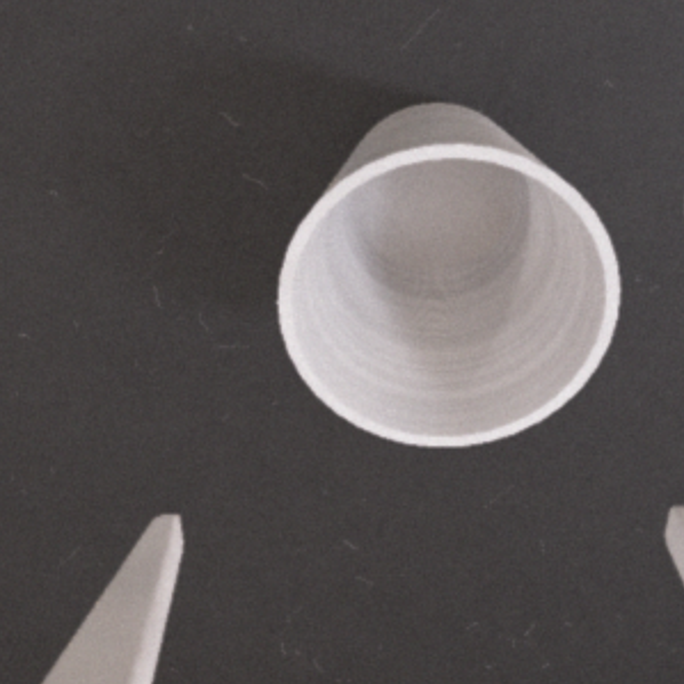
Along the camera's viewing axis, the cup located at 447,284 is 0.291m out.
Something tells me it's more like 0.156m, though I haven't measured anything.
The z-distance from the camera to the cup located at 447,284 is 0.291m.
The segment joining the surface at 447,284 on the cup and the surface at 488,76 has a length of 0.066m.
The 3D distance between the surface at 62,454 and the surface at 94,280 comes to 0.08m.
